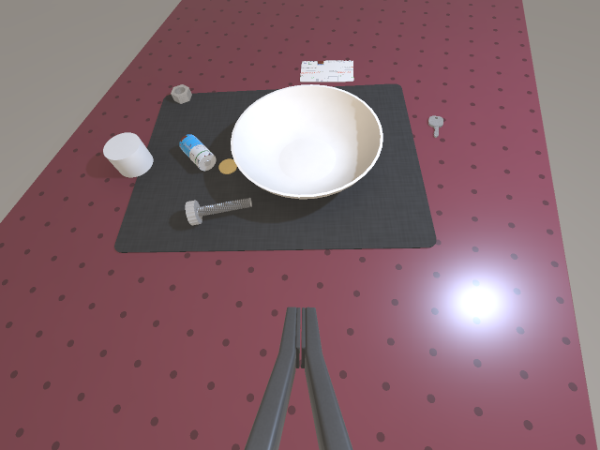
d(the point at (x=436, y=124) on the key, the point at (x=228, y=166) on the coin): 293 mm
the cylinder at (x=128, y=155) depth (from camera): 385 mm
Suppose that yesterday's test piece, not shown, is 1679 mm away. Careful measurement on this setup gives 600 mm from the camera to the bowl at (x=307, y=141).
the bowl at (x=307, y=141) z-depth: 600 mm
